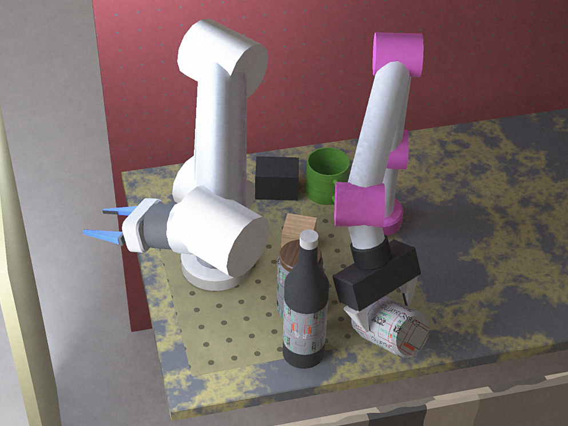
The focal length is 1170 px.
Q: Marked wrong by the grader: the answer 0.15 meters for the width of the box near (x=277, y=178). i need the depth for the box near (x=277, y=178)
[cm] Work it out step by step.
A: Actual span ≈ 8.6 cm
Edge pixels: (255, 177), (298, 179)
Span in the image = sqrt((298 - 255)^2 + (179 - 177)^2) = 43 px
Depth = focal length * actual span / span in the image = 1170 * 8.6 / 43 = 234.0 cm
